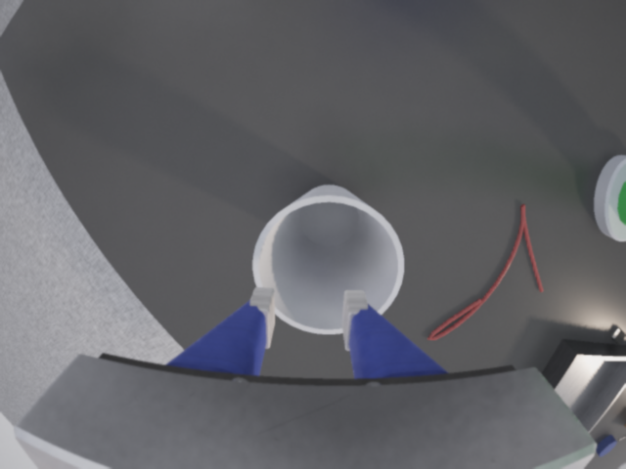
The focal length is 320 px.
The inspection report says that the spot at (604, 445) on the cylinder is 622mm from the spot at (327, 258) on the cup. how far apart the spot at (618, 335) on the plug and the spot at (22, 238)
Approximately 1924mm

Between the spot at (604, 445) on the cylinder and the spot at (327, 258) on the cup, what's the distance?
622mm

